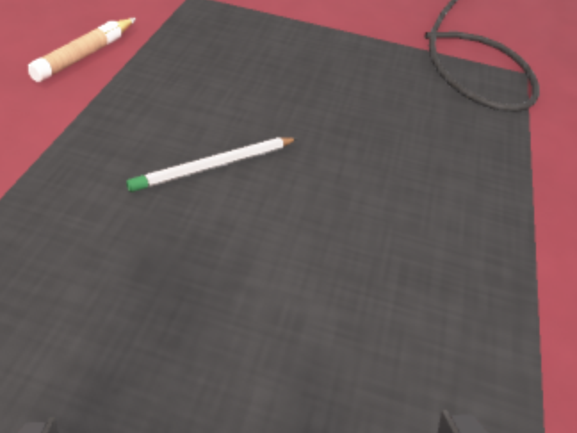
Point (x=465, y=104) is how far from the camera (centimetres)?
45.6
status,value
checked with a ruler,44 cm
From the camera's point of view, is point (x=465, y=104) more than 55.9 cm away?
no
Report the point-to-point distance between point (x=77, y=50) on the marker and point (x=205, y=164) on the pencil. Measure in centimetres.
15
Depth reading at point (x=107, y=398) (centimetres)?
21.7
